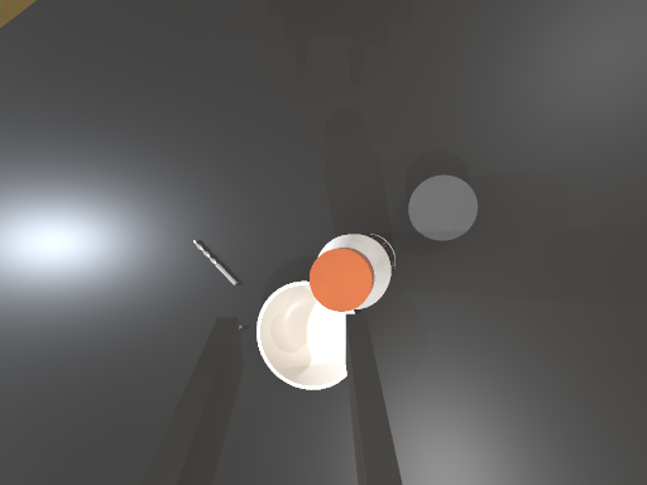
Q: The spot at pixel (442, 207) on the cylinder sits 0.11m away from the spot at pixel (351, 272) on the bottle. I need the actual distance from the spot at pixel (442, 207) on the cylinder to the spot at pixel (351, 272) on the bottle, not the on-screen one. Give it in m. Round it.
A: 0.11
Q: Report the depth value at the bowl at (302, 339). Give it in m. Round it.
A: 0.3
